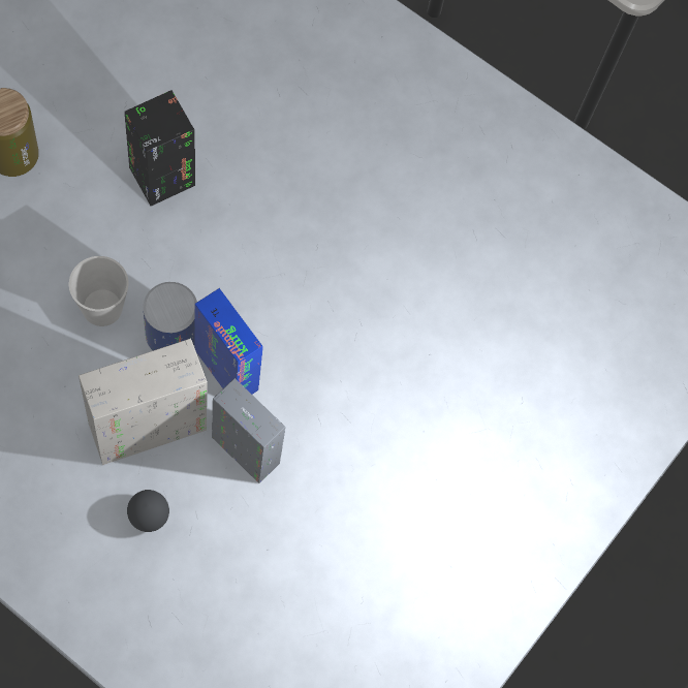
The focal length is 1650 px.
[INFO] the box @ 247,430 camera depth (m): 2.09
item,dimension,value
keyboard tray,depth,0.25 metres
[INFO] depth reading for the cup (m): 2.34
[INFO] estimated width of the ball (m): 0.05
